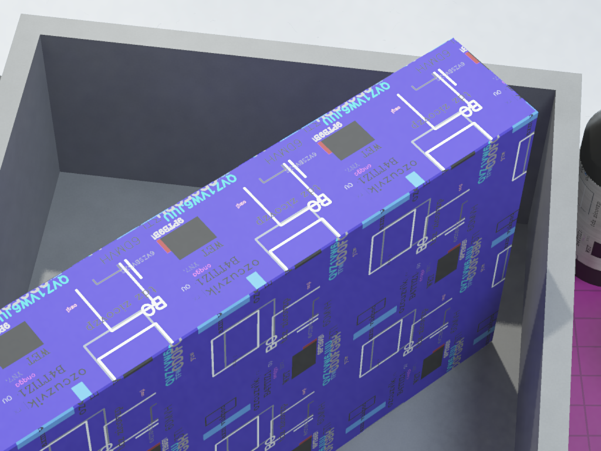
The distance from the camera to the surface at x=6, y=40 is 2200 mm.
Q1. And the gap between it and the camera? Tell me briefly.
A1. The depth is 2200 mm.

